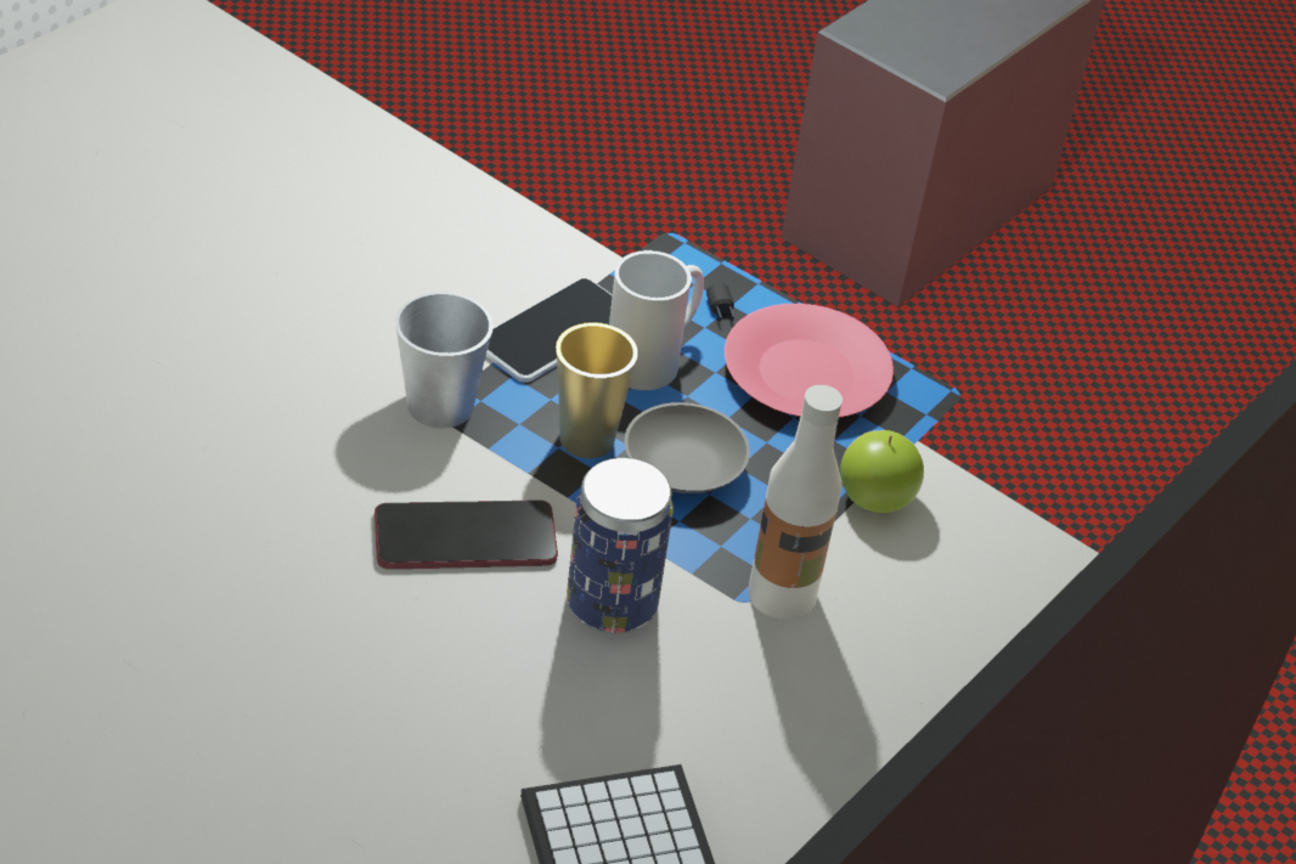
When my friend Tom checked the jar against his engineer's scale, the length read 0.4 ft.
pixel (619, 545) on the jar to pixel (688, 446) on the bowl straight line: 0.7 ft
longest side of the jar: 0.4 ft
